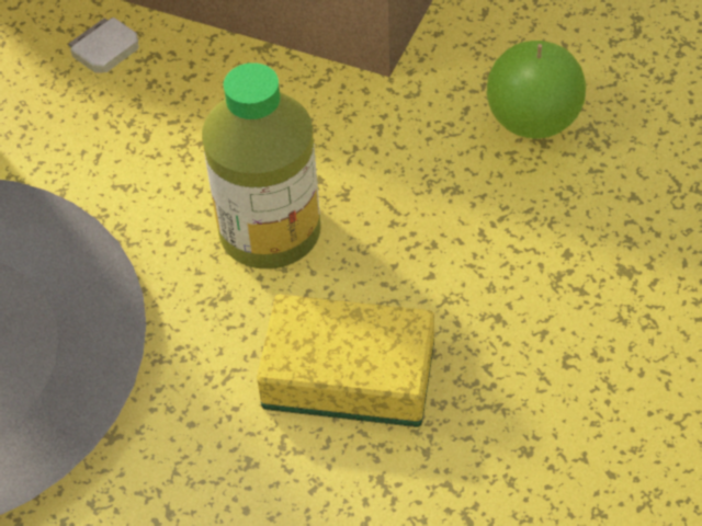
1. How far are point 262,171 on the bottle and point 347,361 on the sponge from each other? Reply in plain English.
Somewhere around 11.4 centimeters.
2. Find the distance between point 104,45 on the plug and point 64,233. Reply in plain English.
About 16 centimeters.
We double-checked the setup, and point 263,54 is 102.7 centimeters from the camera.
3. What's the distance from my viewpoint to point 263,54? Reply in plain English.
That's given as 102.7 centimeters.
